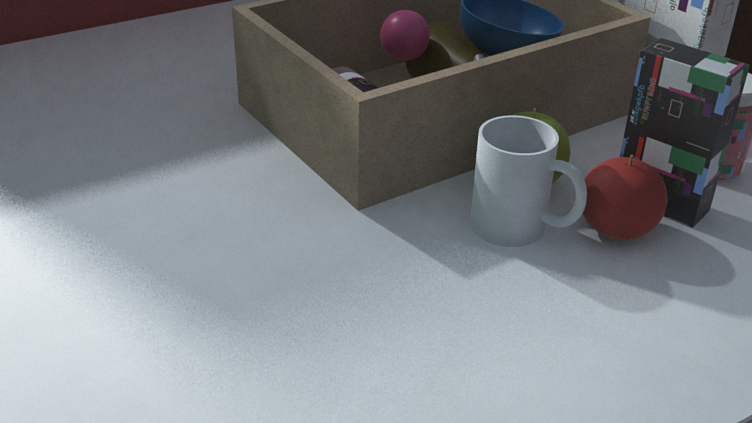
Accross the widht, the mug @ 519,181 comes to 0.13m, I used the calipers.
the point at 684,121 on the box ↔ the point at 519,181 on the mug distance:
0.22m
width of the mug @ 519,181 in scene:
0.13m
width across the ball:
0.07m
